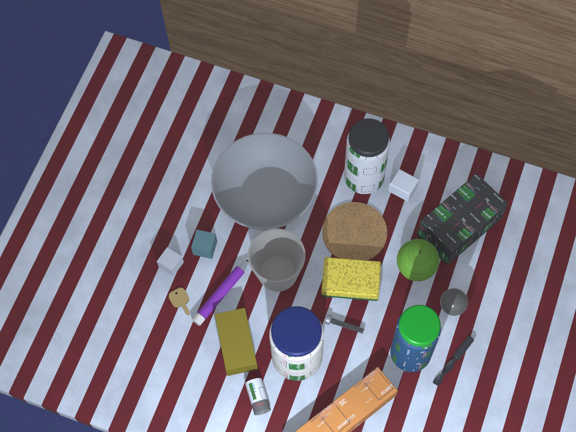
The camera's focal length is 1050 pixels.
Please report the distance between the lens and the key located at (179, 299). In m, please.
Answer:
1.66
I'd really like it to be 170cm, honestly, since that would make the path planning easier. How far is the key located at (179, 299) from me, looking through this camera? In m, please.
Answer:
1.66
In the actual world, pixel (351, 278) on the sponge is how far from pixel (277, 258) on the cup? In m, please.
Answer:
0.13
